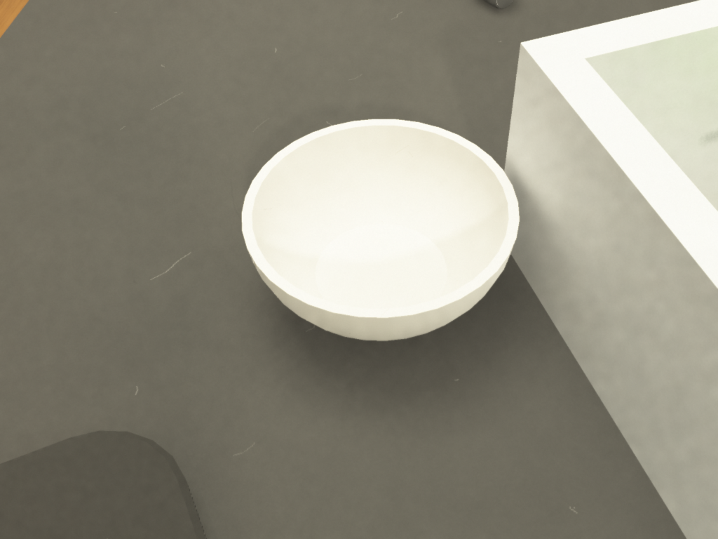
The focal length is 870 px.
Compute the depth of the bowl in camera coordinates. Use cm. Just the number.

29.1

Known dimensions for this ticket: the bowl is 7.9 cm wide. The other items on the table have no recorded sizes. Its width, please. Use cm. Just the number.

7.9

